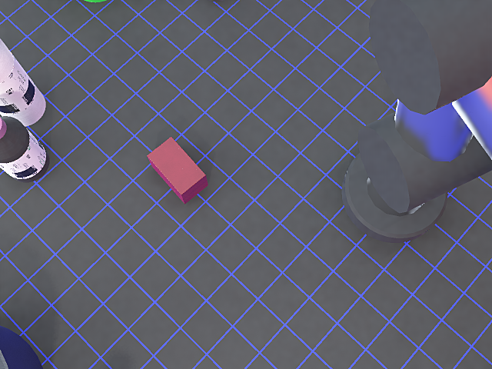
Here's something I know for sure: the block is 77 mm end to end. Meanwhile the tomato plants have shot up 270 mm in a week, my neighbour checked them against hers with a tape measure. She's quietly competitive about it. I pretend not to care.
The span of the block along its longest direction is 77 mm.
